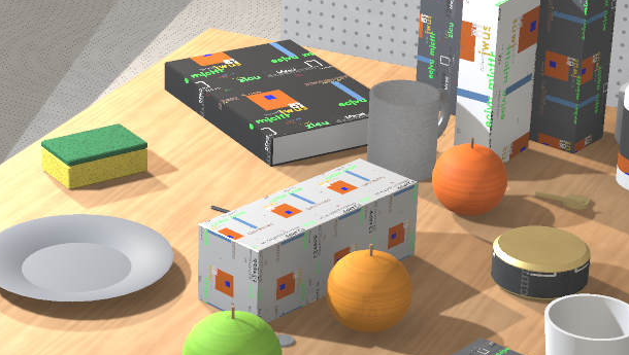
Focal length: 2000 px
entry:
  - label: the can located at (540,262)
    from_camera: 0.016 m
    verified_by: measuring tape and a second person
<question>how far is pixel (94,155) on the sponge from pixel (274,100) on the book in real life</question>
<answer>0.22 m.</answer>
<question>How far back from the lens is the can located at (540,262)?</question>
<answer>About 1.71 m, going by the photo. Is 0.016 m a typo?</answer>
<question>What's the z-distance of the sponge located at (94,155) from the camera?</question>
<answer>1.9 m.</answer>
